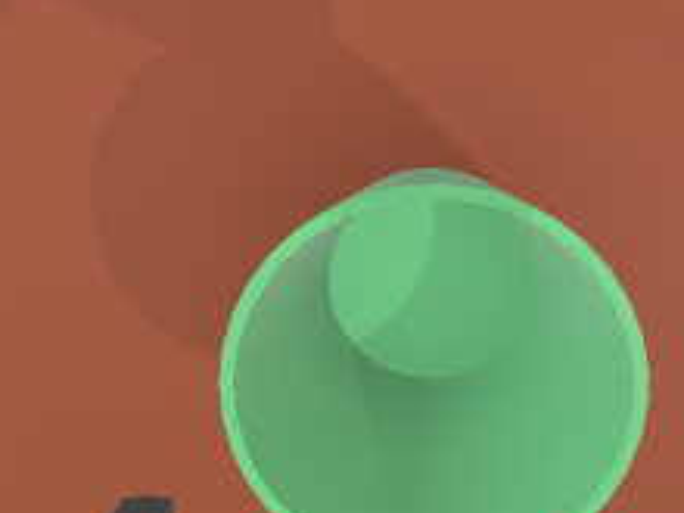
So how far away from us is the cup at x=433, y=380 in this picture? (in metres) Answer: 0.325
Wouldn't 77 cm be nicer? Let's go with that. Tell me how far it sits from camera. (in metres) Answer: 0.325
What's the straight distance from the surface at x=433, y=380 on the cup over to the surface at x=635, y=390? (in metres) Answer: 0.095
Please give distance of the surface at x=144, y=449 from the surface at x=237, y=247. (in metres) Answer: 0.069
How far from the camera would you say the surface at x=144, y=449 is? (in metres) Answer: 0.344
